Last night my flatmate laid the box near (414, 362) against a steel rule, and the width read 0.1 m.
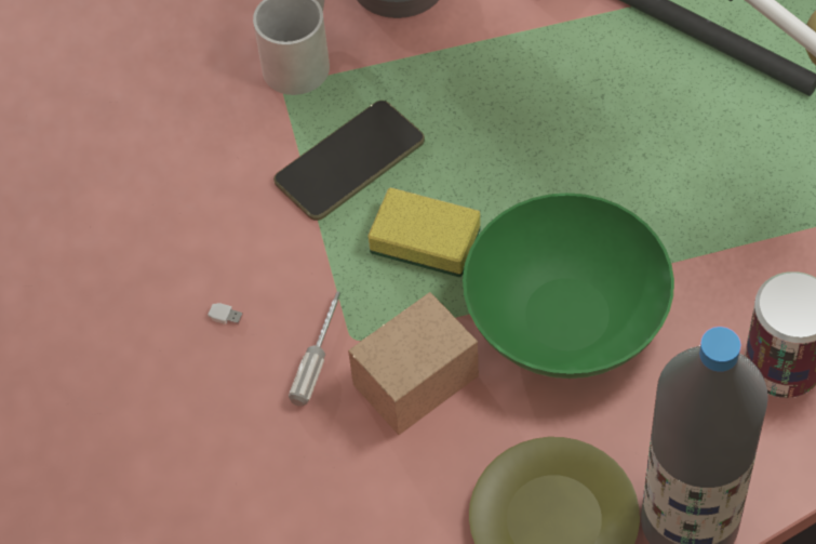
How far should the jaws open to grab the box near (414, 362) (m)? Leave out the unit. 0.1
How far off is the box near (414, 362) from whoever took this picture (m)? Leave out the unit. 1.5
